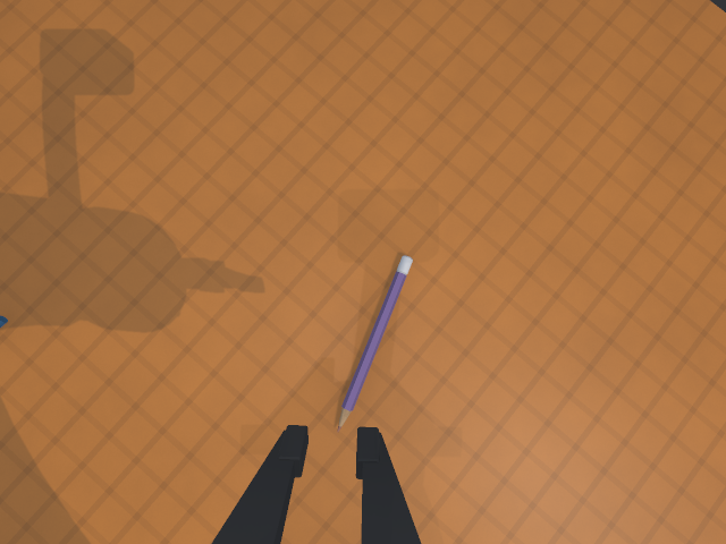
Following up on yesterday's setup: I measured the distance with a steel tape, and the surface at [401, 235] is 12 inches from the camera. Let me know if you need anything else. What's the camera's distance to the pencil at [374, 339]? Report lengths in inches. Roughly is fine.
11 inches
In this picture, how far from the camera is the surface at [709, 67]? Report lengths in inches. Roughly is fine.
13 inches
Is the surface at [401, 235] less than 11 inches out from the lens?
no
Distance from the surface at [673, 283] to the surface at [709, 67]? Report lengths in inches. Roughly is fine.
8 inches
